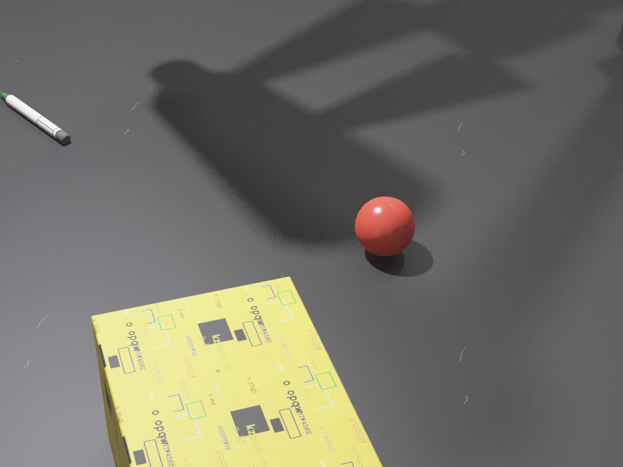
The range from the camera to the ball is 784 mm.
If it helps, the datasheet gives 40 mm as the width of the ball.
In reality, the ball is 40 mm wide.
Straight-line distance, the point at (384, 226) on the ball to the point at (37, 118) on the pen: 318 mm.
